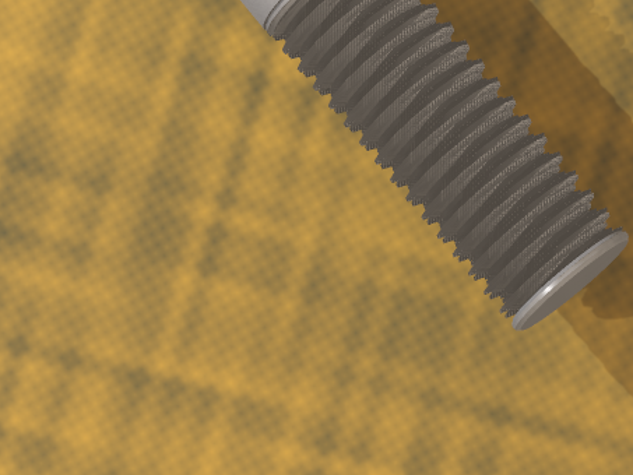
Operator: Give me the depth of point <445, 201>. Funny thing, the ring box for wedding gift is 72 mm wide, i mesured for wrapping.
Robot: Approx. 523 mm.
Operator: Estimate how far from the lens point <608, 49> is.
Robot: Approx. 546 mm.
